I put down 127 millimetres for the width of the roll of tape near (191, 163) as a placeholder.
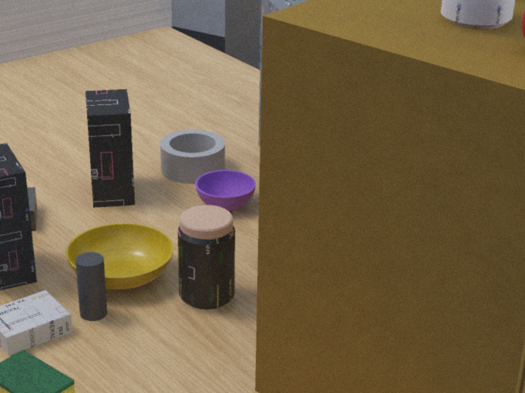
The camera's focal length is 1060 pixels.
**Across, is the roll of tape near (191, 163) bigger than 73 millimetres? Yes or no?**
Yes.

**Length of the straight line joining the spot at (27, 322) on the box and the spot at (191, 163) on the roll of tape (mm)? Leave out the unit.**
475

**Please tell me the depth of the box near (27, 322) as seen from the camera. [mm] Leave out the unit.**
1314

